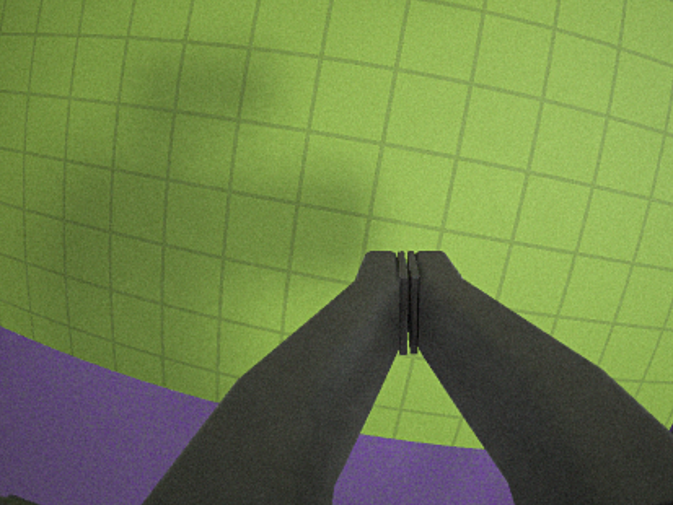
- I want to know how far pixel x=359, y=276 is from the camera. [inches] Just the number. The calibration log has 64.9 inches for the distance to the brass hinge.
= 4.7
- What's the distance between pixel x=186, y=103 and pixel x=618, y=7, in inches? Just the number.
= 9.4
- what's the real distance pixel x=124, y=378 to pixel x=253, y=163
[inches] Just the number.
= 50.5
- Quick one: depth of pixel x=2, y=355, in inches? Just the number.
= 54
